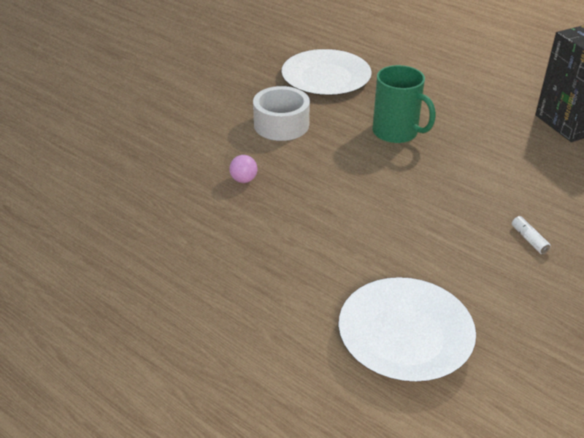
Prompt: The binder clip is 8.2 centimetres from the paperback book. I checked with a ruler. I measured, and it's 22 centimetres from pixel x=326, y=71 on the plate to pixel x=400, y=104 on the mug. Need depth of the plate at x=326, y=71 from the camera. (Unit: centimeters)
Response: 119.3 centimetres.

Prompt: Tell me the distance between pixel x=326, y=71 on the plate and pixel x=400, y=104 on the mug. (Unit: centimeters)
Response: 22 centimetres.

